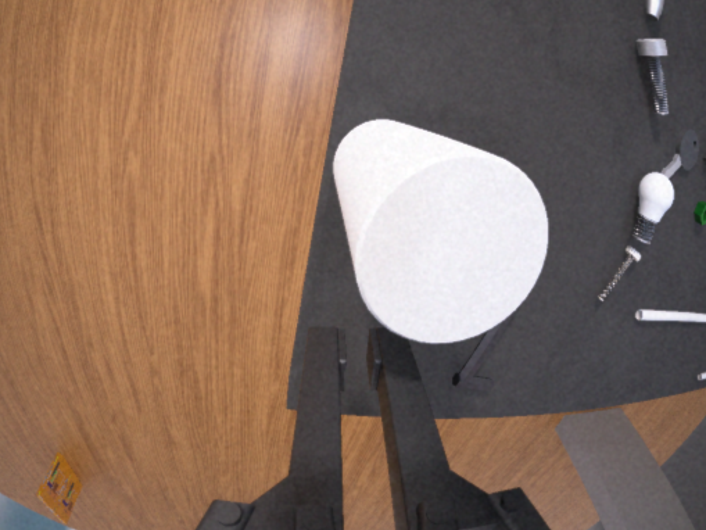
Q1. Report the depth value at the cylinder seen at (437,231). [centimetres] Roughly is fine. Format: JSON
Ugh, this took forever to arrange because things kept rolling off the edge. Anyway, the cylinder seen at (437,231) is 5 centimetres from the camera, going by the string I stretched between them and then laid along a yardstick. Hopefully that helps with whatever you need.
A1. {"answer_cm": 5}

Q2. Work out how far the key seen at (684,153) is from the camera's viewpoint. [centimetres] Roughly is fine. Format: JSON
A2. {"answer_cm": 12}

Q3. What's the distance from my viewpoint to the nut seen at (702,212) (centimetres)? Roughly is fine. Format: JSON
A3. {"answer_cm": 13}

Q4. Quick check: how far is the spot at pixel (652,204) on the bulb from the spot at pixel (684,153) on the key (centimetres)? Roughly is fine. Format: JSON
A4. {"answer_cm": 5}

